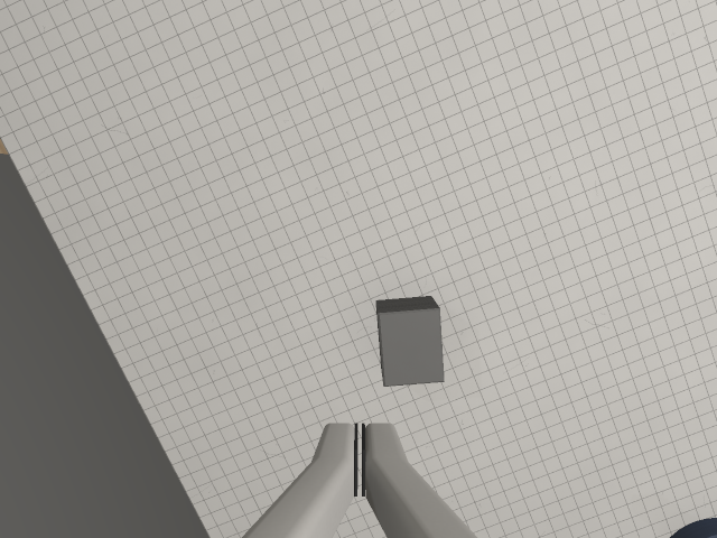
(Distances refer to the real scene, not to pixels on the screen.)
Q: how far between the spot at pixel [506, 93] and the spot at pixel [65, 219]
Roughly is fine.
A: Measured point to point, the spot at pixel [506, 93] and the spot at pixel [65, 219] are 13 inches apart.
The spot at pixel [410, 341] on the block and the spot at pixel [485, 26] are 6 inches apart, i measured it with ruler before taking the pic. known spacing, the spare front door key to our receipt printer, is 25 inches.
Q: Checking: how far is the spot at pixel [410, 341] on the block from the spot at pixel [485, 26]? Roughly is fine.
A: The distance from the spot at pixel [410, 341] on the block to the spot at pixel [485, 26] is 6 inches.
